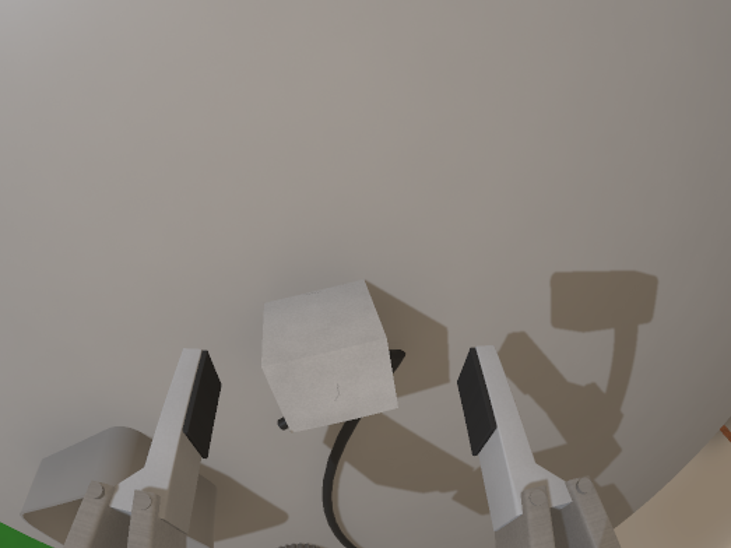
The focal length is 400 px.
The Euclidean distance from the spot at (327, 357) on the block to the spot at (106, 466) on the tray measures 135 mm.
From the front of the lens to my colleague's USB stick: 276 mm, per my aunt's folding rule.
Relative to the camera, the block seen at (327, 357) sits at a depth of 123 mm.
